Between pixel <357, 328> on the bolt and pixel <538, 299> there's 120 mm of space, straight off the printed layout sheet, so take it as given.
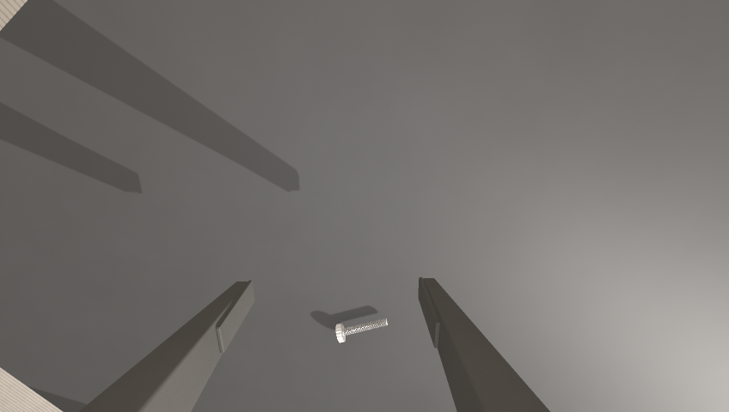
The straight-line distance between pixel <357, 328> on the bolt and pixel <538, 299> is 120 mm.
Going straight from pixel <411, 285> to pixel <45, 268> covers 228 mm.
